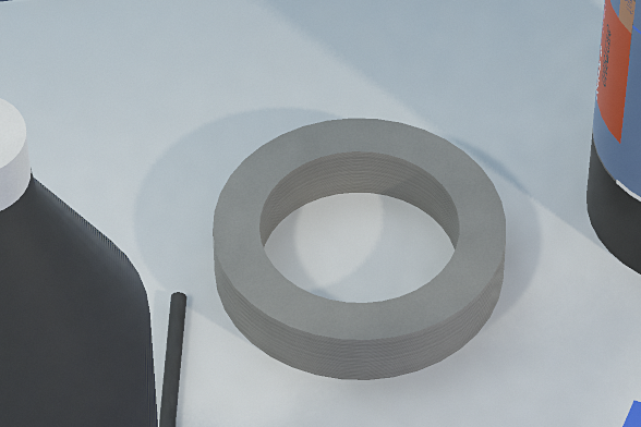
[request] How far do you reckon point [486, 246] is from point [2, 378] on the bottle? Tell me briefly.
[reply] They're about 36.1 centimetres apart.
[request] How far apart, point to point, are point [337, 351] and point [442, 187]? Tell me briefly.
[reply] The distance is about 8.6 centimetres.
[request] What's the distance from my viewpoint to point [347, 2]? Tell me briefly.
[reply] The depth is 127.6 centimetres.
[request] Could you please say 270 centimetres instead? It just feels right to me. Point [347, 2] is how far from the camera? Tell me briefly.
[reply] 127.6 centimetres, roughly.
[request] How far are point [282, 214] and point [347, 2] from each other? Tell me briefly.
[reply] Straight line: 12.2 centimetres.
